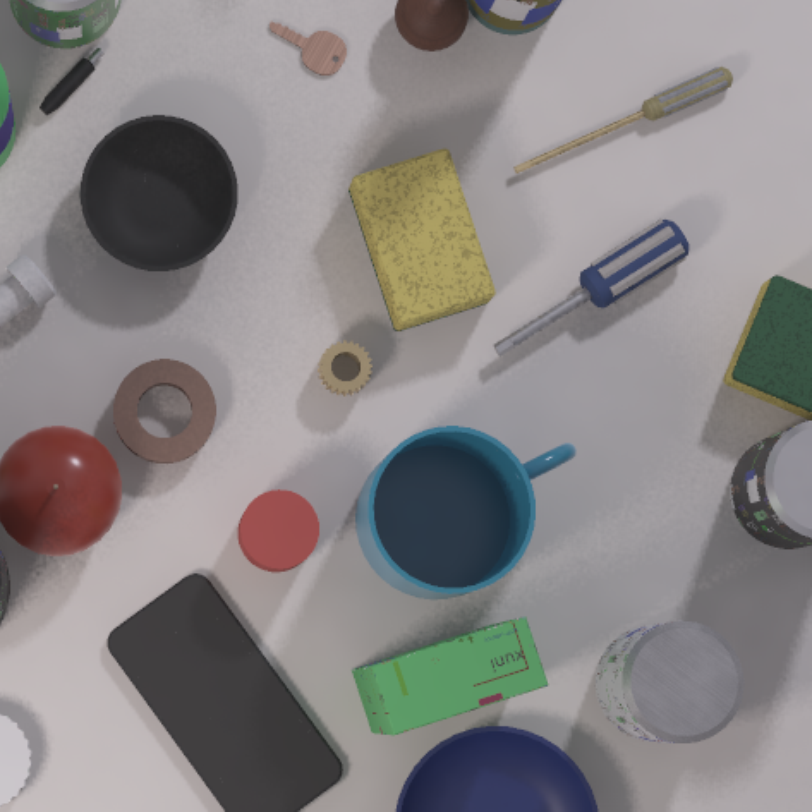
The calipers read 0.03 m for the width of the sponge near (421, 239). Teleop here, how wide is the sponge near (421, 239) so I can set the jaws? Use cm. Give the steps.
Physical size = 3.0 cm, as given
There's nothing to calculate: the width is 3.0 cm.
